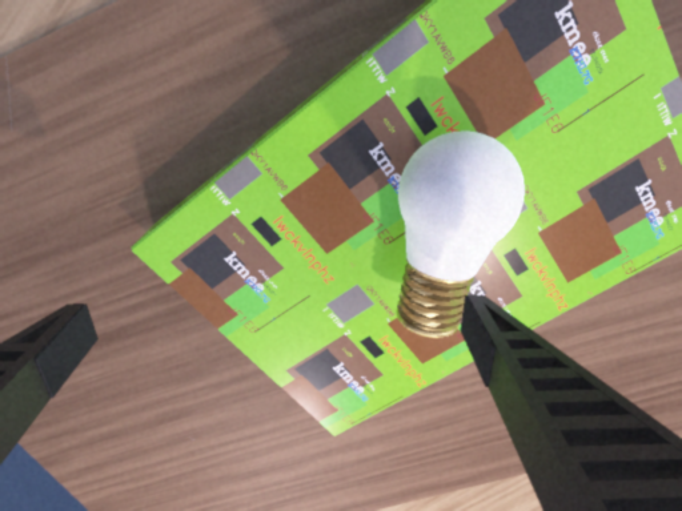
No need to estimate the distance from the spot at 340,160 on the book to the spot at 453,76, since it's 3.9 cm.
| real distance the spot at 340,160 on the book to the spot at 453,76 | 3.9 cm |
